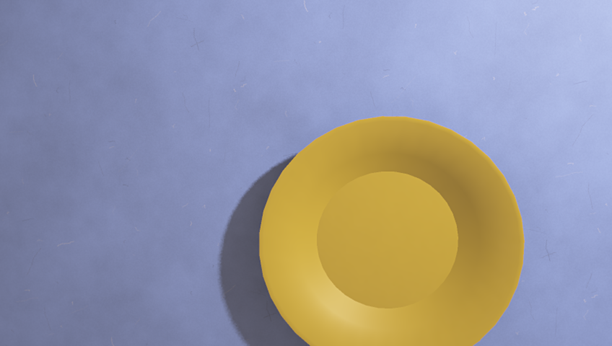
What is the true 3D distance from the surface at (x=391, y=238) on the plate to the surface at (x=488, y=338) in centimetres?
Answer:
~9.7 centimetres
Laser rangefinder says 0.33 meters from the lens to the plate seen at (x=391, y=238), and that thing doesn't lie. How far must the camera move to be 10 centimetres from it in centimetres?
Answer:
23 centimetres
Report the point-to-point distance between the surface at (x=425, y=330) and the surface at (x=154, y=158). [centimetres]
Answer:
~21.2 centimetres
